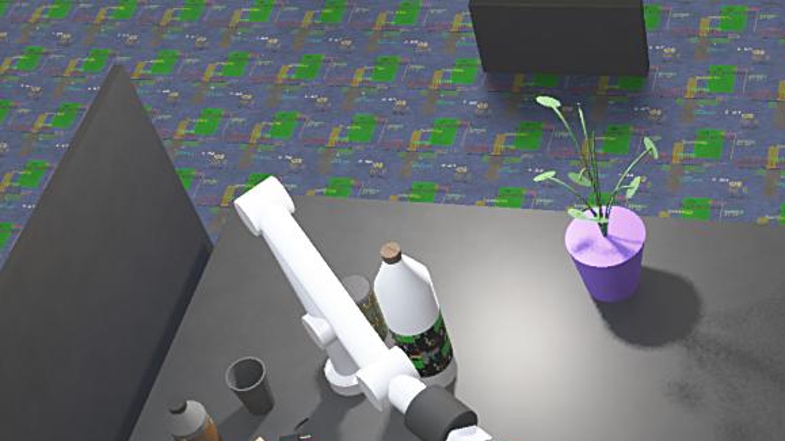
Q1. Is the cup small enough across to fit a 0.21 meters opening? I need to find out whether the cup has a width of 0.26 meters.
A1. Yes.

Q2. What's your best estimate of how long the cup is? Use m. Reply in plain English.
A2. Around 0.1 meters, longest side.

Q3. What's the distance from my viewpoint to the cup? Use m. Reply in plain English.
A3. The camera is 2.33 meters from the cup.

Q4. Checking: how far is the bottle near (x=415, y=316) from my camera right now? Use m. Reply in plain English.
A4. It's 2.13 meters away.

